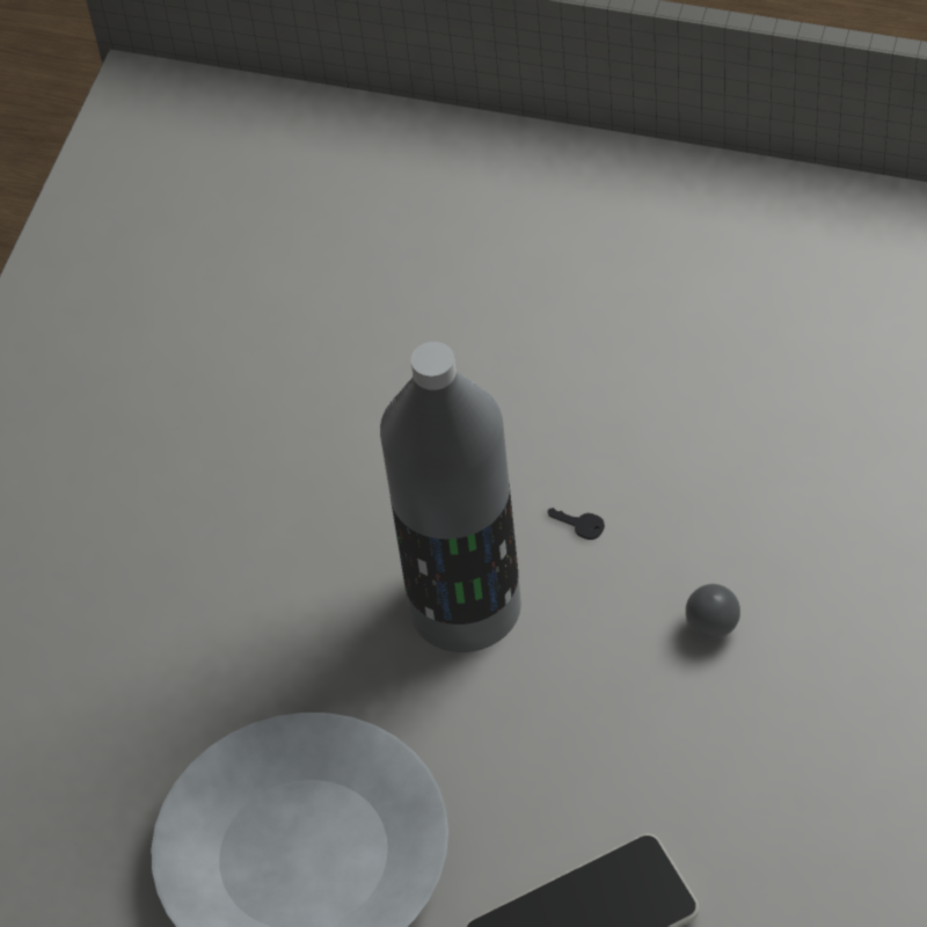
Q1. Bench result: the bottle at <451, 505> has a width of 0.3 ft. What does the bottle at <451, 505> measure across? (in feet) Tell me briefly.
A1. From what you told me, 0.3 ft.

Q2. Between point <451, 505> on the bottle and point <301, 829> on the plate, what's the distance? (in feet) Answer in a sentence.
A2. It comes to 1 ft.

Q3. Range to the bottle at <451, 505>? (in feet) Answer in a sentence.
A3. That's 6.8 ft.

